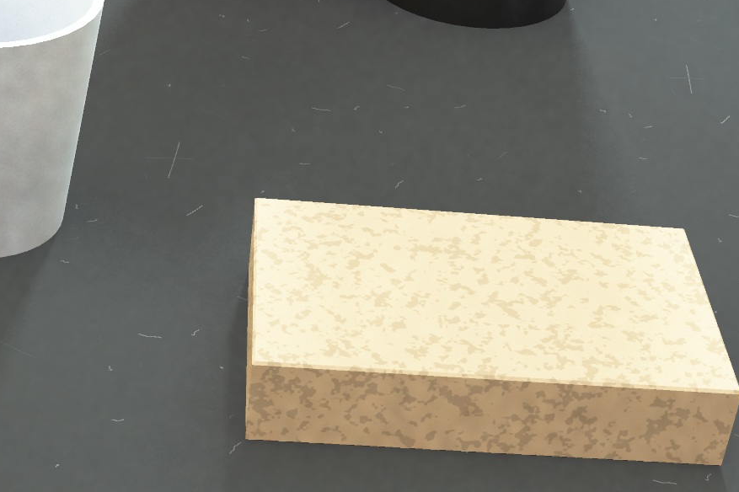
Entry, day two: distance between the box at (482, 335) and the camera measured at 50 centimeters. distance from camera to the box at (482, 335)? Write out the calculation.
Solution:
Depth ≈ 50.0 cm (as stated)
No estimate is needed, so the answer is 50.0 cm.
